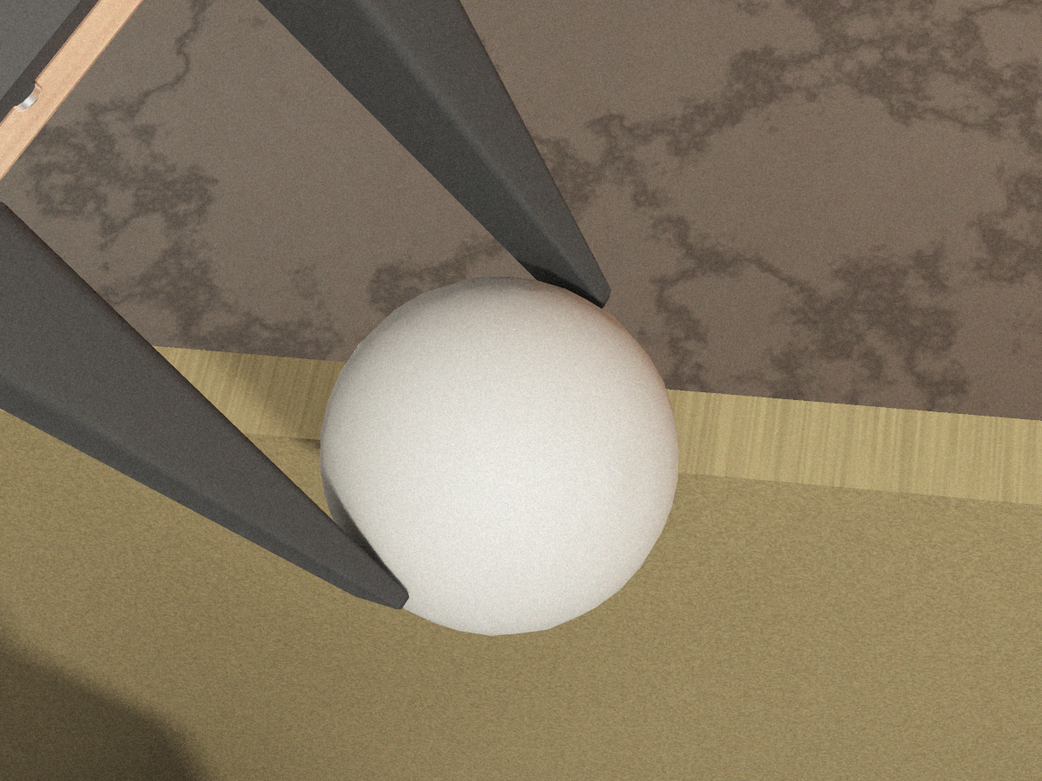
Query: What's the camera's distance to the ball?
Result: 0.388 meters.
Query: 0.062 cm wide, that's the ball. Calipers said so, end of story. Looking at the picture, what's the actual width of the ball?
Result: About 0.062 meters, going by the photo. Is 0.062 cm a typo?
